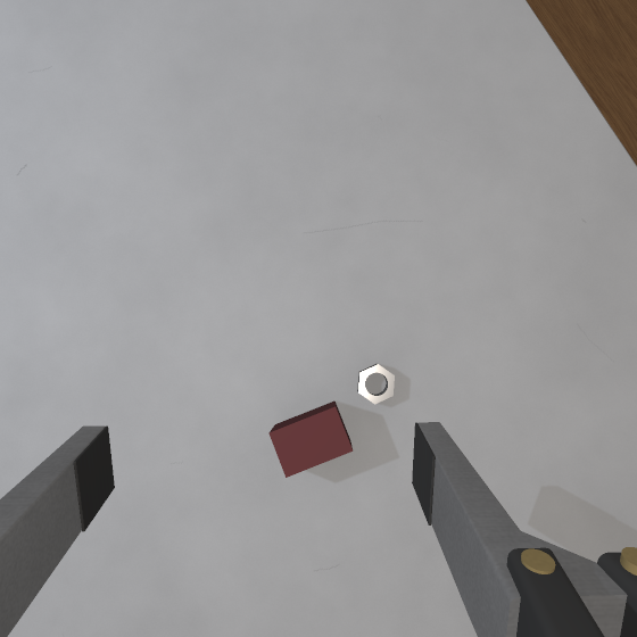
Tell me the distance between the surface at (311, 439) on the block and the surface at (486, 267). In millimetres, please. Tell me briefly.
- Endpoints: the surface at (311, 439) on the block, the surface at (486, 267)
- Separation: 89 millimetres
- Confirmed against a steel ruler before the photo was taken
The answer is 89 millimetres.
